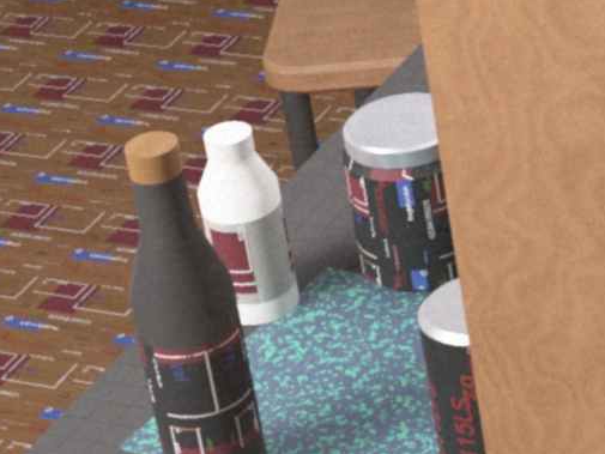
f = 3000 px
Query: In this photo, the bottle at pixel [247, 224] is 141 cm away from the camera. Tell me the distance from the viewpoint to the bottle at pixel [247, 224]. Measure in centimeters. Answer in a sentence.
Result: The bottle at pixel [247, 224] is at a depth of 141 cm.
